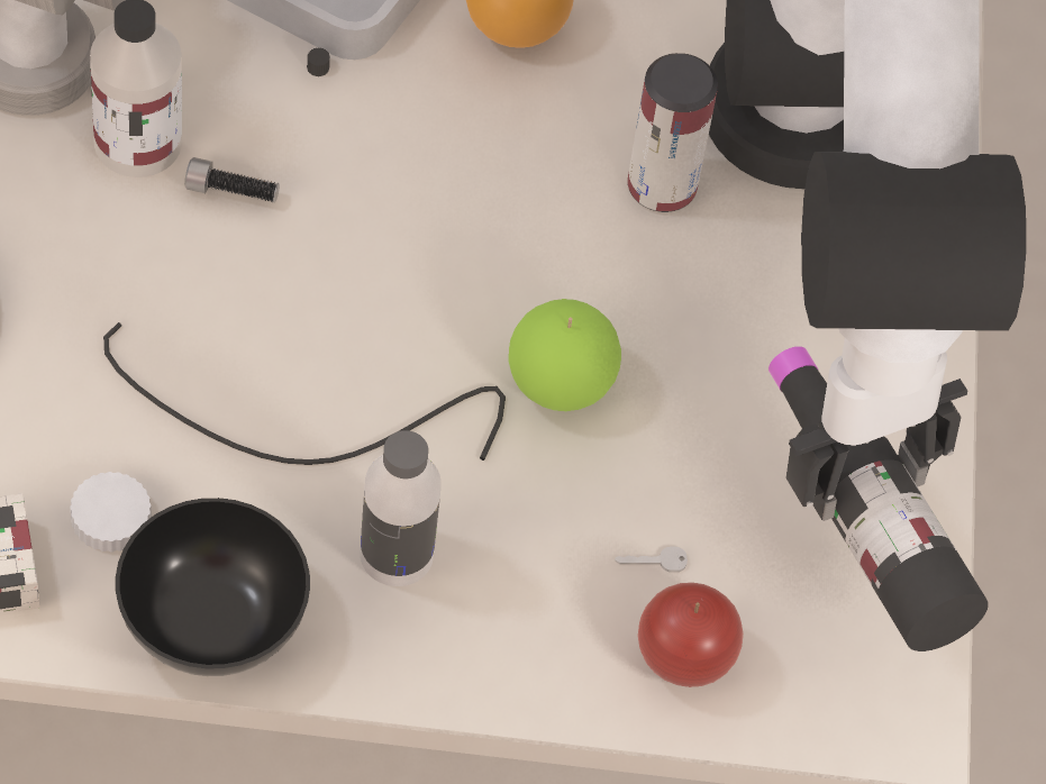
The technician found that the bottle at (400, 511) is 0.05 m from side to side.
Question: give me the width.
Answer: 0.05 m wide.

